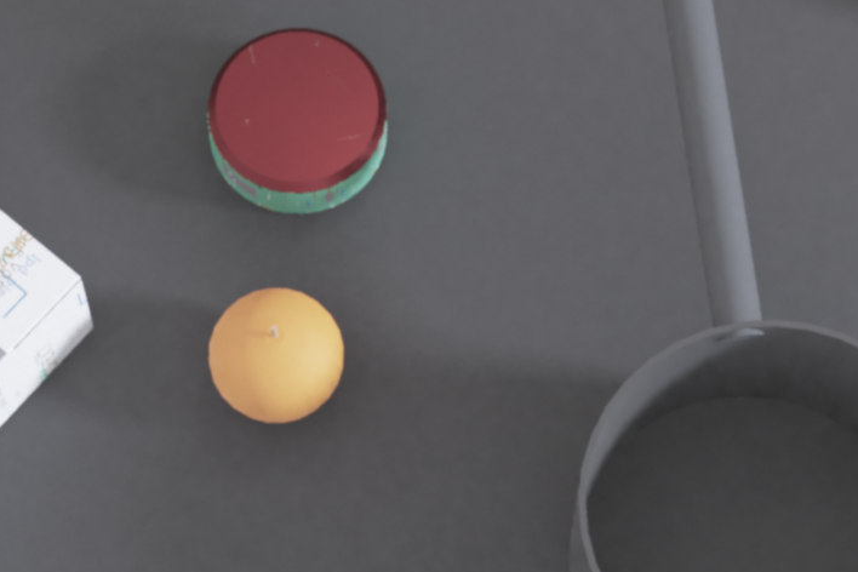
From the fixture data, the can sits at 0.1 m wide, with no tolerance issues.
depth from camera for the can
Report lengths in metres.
1.65 m.

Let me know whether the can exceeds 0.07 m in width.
Yes.

